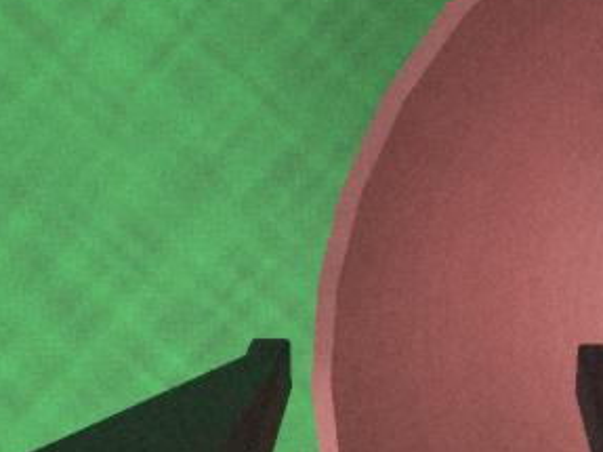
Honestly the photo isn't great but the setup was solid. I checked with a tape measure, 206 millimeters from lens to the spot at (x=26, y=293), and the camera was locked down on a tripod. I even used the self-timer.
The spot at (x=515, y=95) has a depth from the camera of 157 millimeters.
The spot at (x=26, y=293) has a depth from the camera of 206 millimeters.
